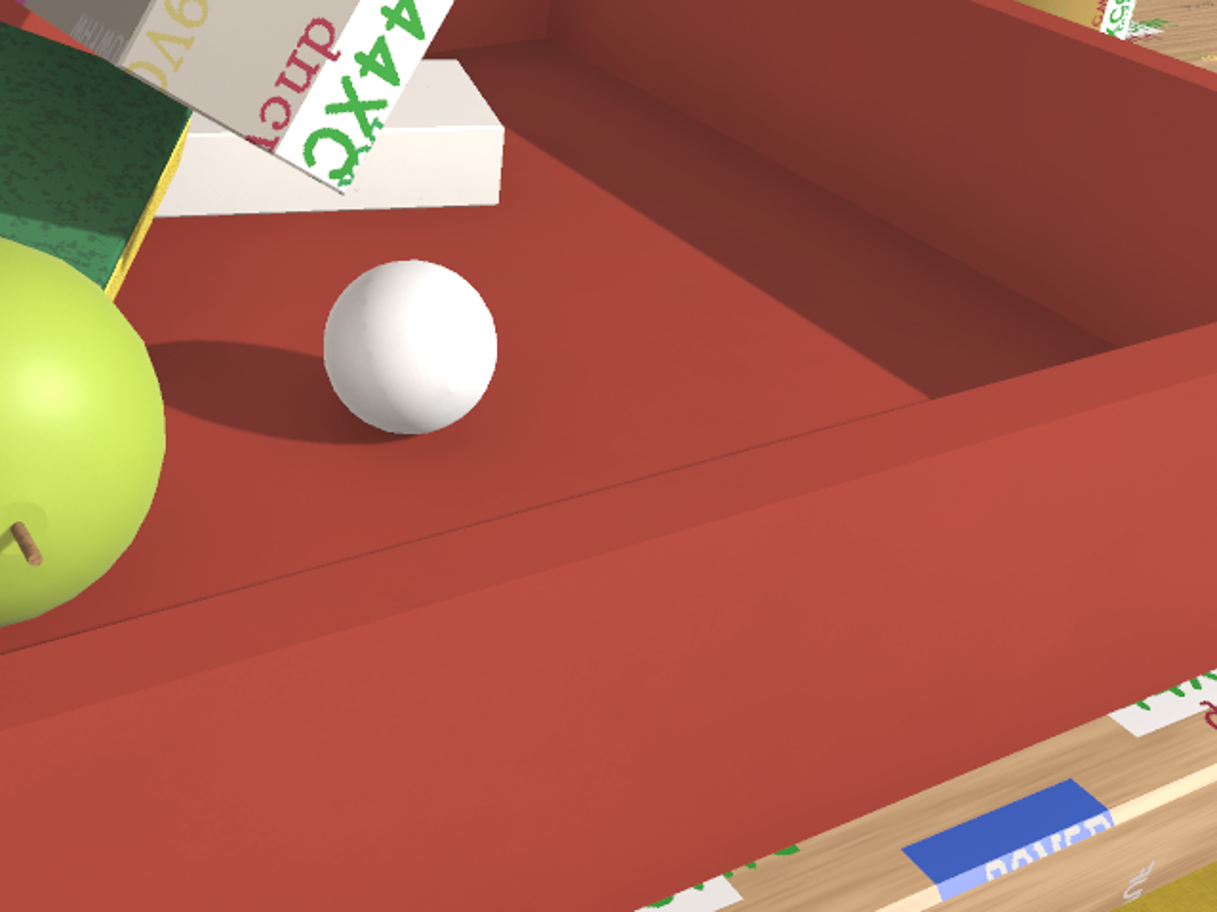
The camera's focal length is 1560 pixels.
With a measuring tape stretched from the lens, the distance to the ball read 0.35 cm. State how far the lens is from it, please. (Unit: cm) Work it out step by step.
0.35 cm can't be right, so I'll go by the picture.
Real size ≈ 3.8 cm
Edges: (324, 347), (496, 347)
Size in pixels = 496 - 324 = 172 px
Distance = focal length · real size / size in pixels = 1560 · 3.8 / 172 = 34.5 cm
